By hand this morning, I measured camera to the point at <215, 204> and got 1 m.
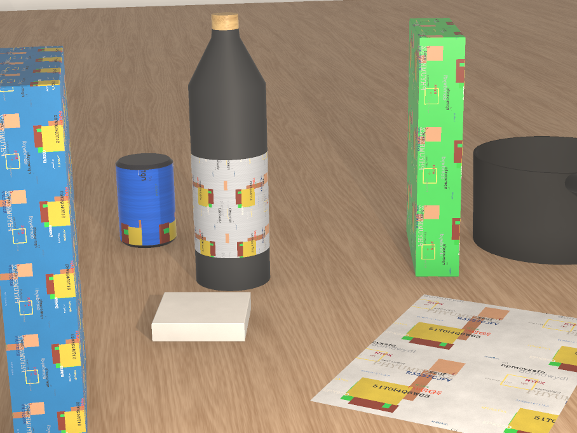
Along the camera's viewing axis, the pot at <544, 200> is 1.06 m out.
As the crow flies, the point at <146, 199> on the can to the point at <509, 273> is 0.36 m.
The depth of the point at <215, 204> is 1 m.
